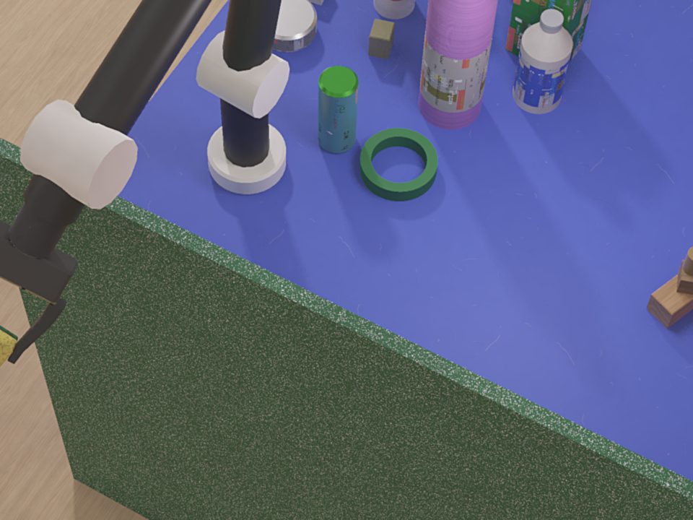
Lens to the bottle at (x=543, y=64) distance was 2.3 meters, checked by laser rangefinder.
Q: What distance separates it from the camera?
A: Based on your figure, 2.3 meters.
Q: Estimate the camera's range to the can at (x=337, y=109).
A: 2.26 meters.
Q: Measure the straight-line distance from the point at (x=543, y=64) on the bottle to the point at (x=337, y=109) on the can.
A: Straight line: 0.3 meters.
